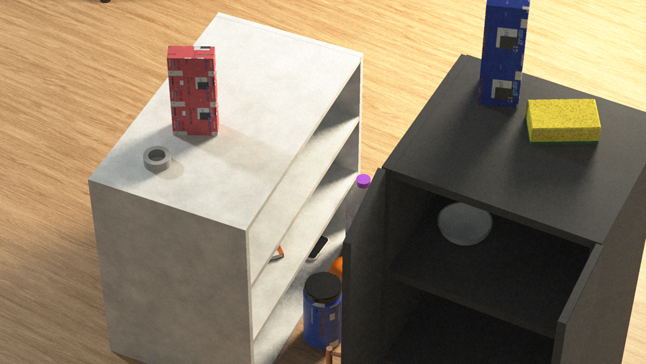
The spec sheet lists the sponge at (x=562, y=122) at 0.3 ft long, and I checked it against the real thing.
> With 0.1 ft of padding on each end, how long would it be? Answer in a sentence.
That would be 0.5 ft.
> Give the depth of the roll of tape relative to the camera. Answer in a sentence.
The depth is 7.8 ft.
